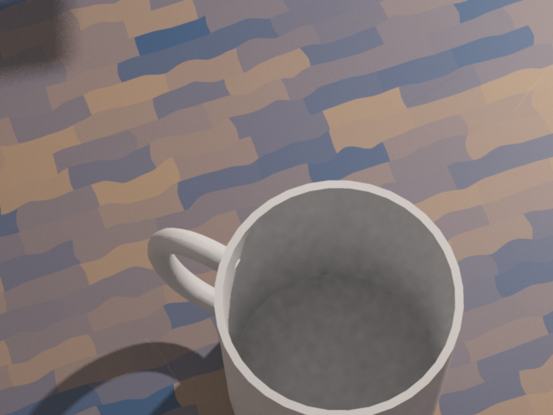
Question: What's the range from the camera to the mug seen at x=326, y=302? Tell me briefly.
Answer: Maybe 28.4 in.

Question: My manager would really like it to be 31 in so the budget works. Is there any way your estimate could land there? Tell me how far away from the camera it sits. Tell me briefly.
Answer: About 28.4 in.

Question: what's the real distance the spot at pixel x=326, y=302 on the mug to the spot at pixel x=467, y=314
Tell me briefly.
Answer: I'd say 2.4 in.

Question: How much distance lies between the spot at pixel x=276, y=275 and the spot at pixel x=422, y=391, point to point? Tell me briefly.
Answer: Around 4.5 in.

